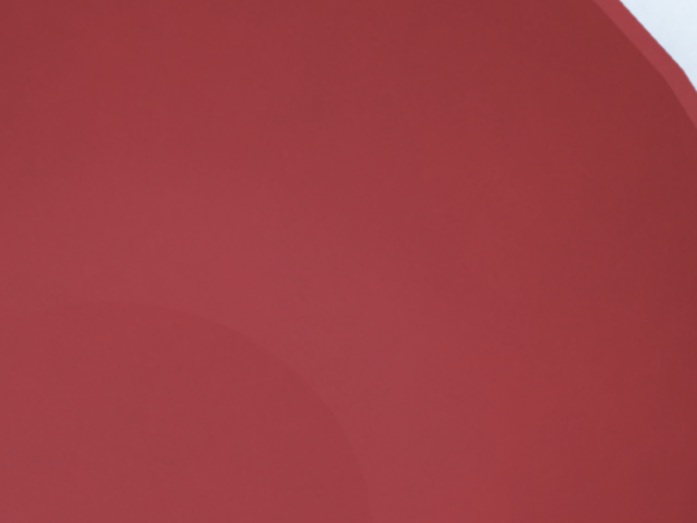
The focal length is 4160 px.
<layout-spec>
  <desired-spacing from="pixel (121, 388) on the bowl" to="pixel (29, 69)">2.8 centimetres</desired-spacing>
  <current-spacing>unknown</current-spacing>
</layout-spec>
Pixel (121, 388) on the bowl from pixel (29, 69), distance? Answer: 4.8 centimetres
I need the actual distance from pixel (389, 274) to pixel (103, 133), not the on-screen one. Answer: 4.7 centimetres
